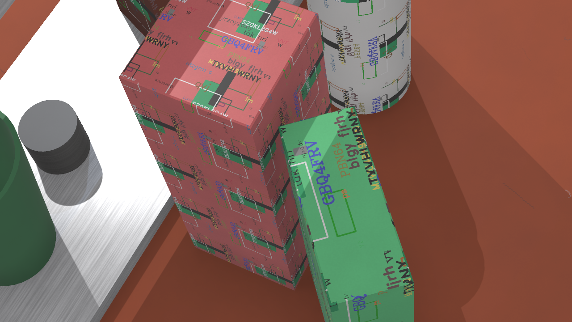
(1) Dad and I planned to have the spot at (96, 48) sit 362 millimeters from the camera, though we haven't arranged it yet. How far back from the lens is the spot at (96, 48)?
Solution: 737 millimeters.
